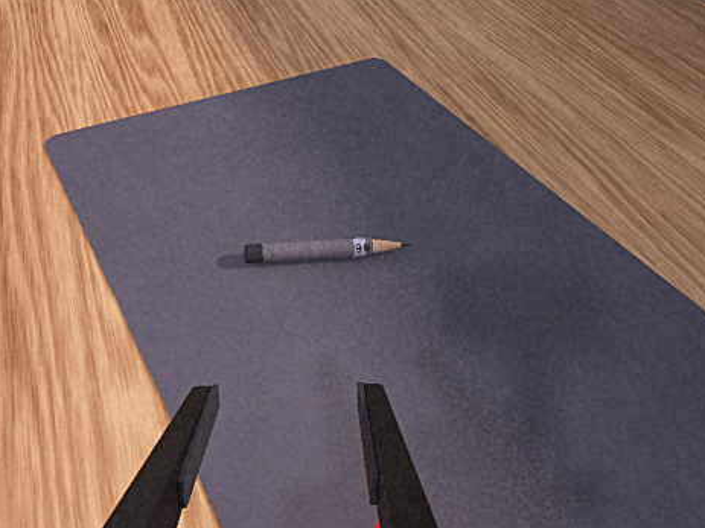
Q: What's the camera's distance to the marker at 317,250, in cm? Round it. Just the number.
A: 34
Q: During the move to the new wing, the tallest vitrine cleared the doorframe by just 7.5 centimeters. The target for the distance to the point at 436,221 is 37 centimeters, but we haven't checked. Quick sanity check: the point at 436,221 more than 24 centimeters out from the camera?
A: yes
